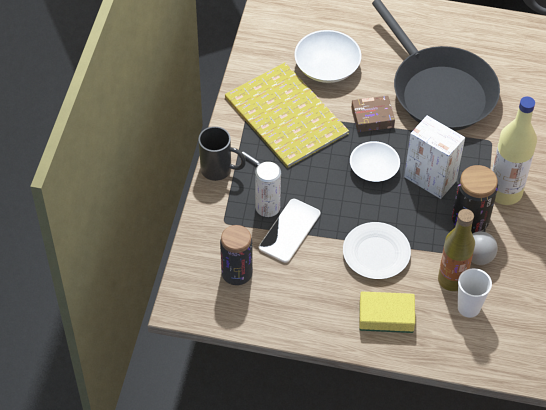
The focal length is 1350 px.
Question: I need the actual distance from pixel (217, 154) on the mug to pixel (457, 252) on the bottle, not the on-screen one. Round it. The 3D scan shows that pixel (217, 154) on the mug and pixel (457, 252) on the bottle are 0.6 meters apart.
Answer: 0.6 meters

